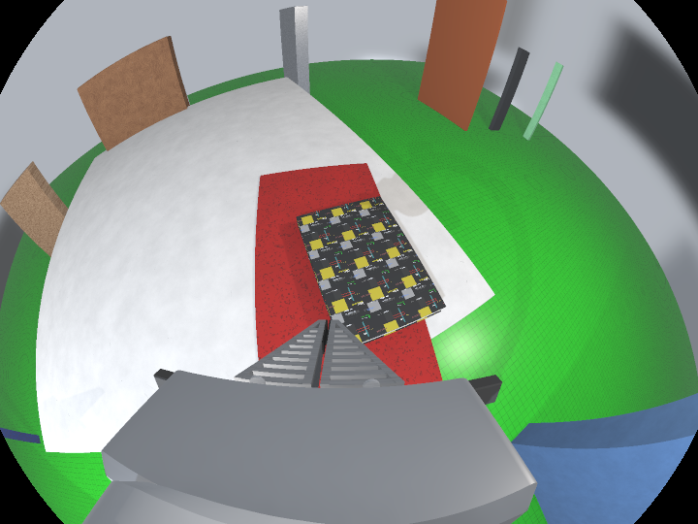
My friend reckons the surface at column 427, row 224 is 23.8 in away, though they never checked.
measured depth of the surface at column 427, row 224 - 17.9 in.
